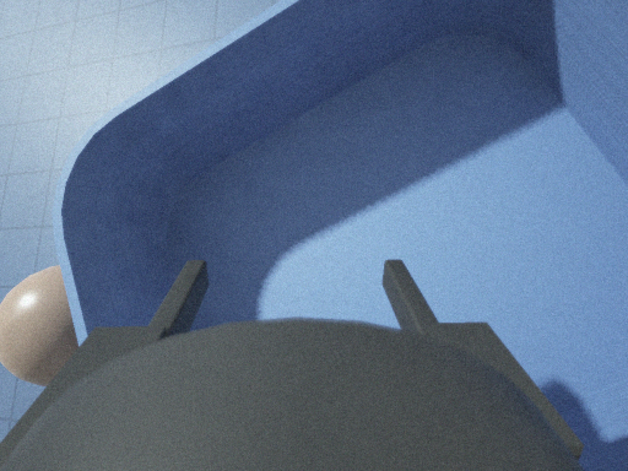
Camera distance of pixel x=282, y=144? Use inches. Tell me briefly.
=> 8.6 inches.
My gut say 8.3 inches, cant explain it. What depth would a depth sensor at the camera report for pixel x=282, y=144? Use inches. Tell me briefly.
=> It's 8.6 inches away.
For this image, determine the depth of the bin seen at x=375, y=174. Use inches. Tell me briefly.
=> About 7.9 inches from the camera.
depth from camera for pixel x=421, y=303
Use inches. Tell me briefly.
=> About 3.9 inches from the camera.
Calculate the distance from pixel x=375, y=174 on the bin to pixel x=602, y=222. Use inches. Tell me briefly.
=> roughly 4.4 inches
